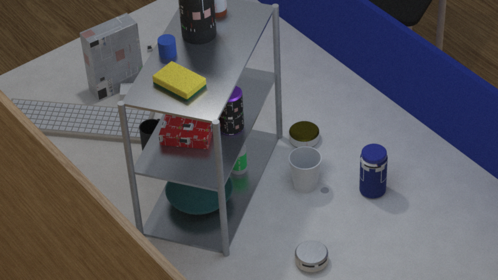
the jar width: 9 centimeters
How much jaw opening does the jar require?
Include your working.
Physical size ≈ 9.0 cm (your figure)
So the width is 9.0 cm.
